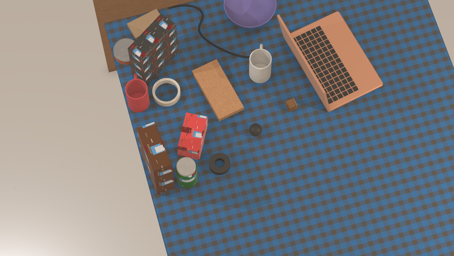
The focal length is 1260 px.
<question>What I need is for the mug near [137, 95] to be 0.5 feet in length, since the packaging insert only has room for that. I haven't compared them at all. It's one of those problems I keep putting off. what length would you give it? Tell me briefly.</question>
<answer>0.4 feet end to end.</answer>
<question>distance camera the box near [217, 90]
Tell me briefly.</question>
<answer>That's 13.5 feet.</answer>
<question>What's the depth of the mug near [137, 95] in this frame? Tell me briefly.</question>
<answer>The mug near [137, 95] sits about 13.5 feet away.</answer>
